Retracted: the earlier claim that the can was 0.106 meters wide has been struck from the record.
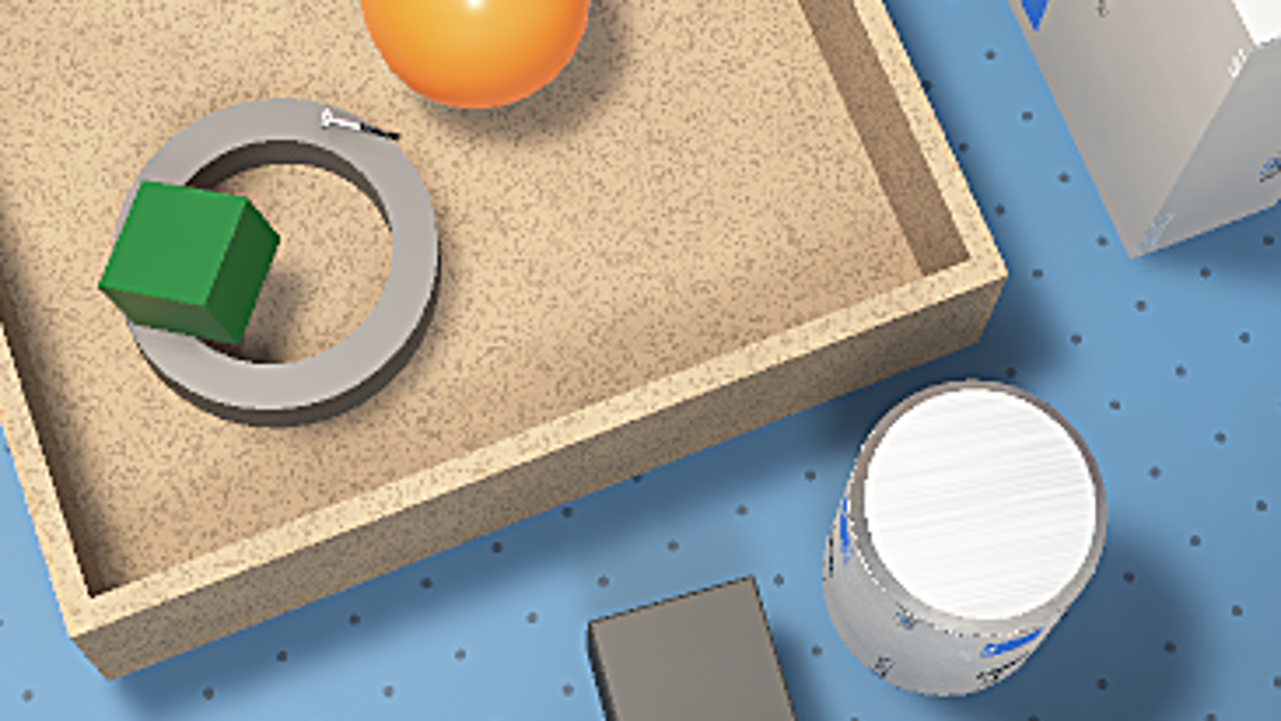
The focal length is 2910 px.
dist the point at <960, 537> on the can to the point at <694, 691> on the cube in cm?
Estimated: 9.9 centimeters.
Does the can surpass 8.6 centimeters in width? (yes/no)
no
